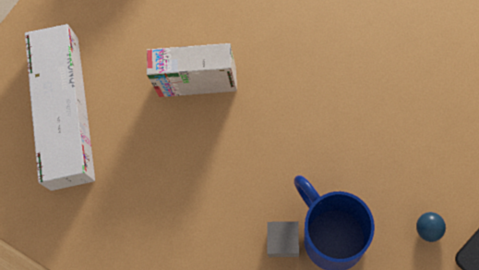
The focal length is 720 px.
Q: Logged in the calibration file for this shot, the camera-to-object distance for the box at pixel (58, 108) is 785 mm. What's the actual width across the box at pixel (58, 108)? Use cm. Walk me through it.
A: Depth = 78.5 cm, as given
Endpoints: (33, 110), (85, 104)
Span in the image = √((85 - 33)² + (110 - 104)²) = 52 px
True span = depth × span in the image / focal length = 78.5 × 52 / 720 = 5.7 cm
